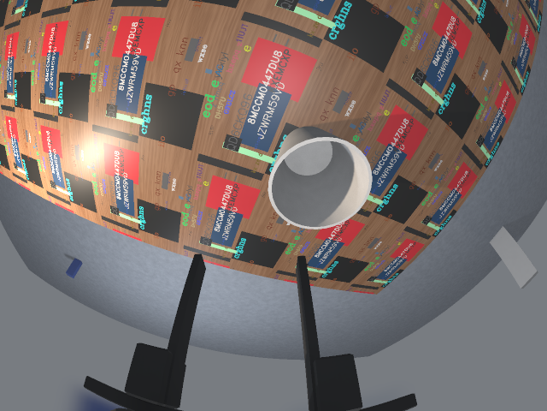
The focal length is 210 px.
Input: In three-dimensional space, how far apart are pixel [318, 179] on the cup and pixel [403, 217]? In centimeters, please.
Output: 17.7 centimetres
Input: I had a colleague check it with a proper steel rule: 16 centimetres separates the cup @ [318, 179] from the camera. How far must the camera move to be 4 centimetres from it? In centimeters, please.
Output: 12 centimetres
